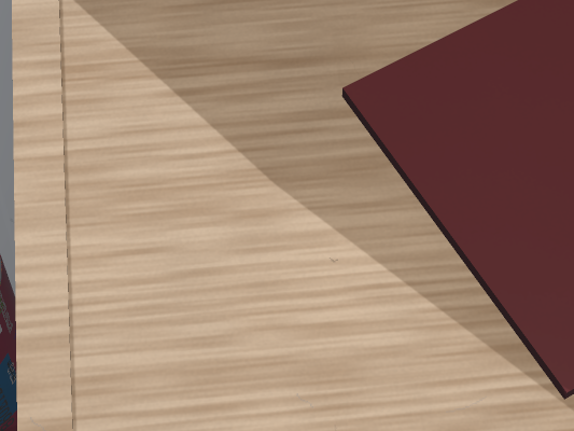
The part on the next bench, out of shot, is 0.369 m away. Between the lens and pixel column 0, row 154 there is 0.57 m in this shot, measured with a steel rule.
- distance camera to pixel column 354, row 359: 0.234 m.
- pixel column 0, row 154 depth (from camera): 0.57 m.
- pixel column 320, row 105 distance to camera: 0.257 m.
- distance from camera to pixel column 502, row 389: 0.232 m.
